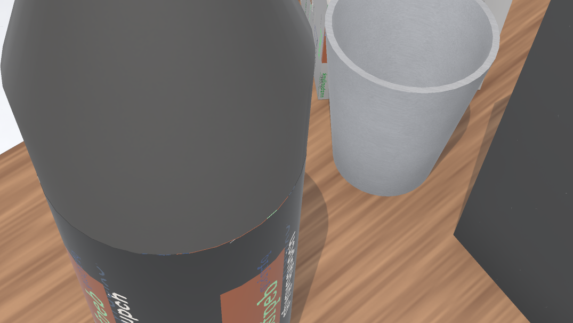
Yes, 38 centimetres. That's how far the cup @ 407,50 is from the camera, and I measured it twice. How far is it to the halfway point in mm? Going by the figure you gave, it's 190 millimetres.
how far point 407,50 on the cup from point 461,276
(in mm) Straight line: 112 millimetres.
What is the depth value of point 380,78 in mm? Depth: 394 millimetres.
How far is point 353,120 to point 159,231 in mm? It comes to 170 millimetres.
